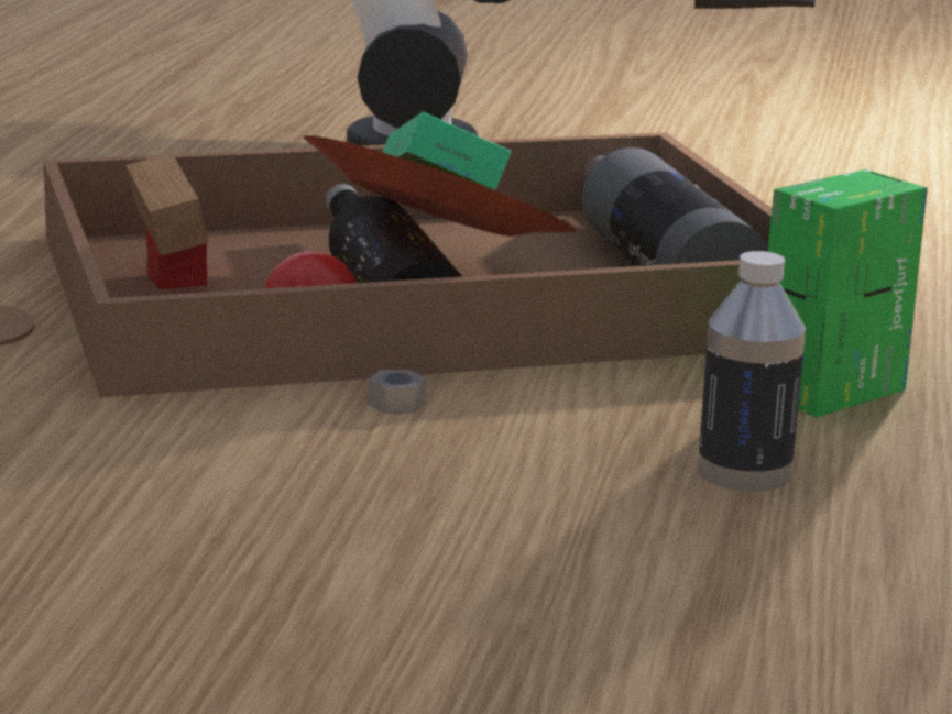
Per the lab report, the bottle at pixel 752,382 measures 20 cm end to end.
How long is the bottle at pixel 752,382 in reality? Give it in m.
0.2 metres.
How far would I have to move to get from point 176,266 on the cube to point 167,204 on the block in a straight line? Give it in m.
0.09 metres.
